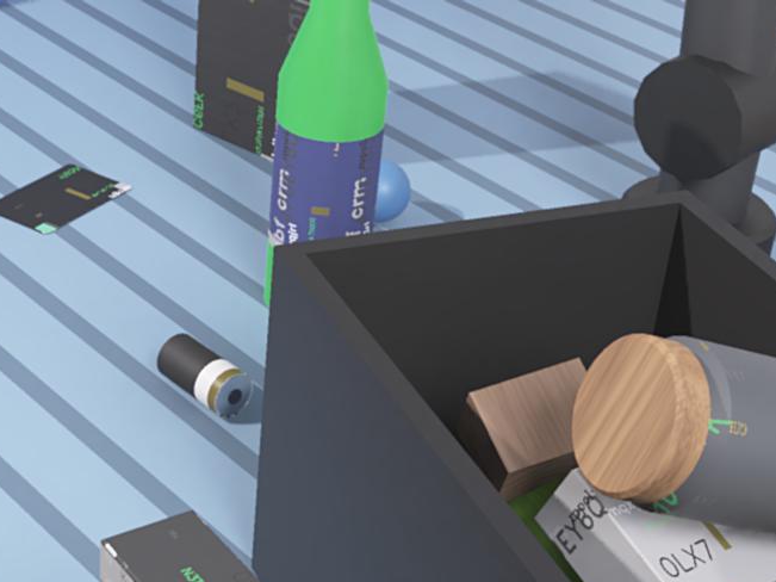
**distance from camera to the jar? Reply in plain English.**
Along the camera's viewing axis, the jar is 58.4 cm out.

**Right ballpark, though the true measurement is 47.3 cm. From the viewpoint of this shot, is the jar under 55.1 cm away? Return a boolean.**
True

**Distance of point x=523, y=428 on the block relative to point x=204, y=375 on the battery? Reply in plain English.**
Measured point to point, point x=204, y=375 on the battery and point x=523, y=428 on the block are 21.5 cm apart.

